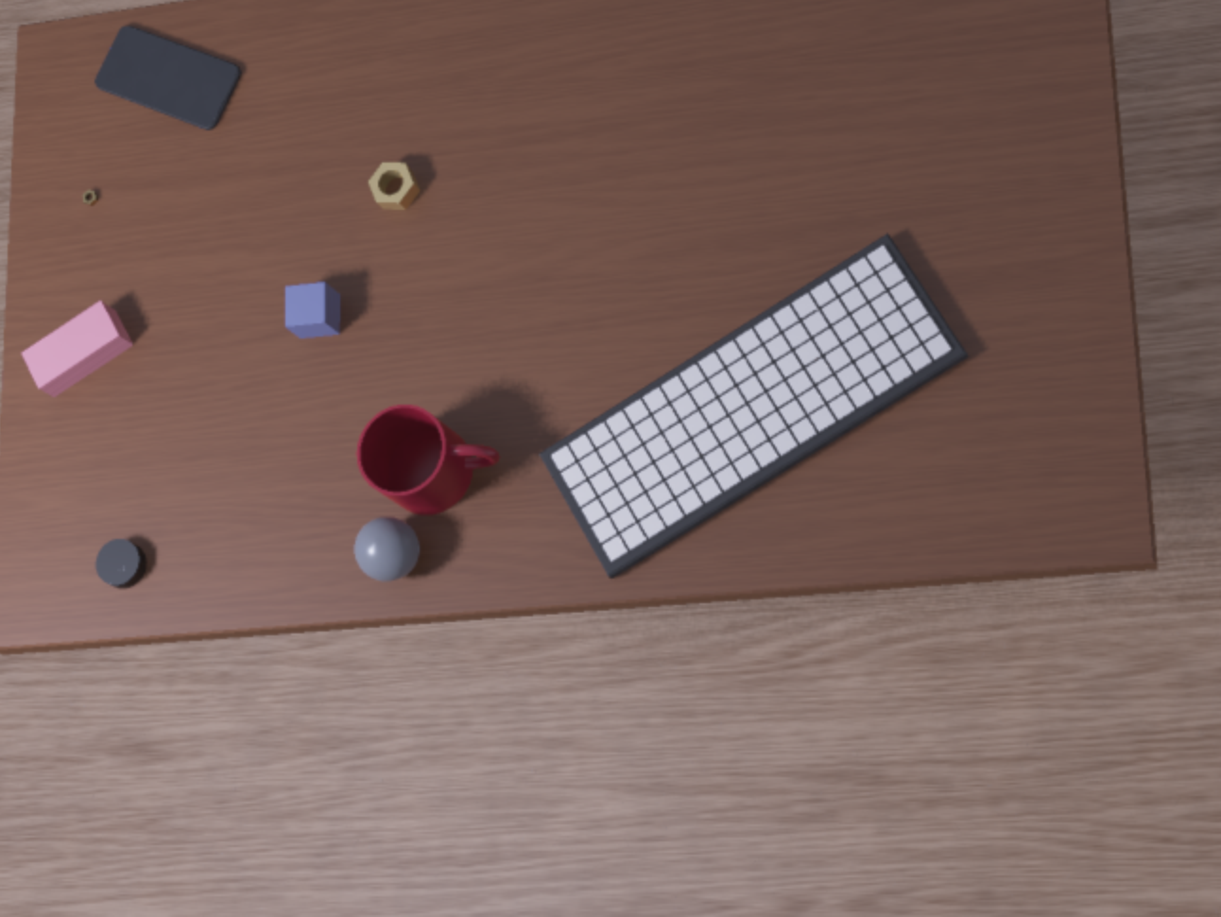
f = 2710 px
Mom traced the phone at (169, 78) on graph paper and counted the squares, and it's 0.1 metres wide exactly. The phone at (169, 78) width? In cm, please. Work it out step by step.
Actual size: about 10.0 cm (your figure)
So the width is 10.0 cm.
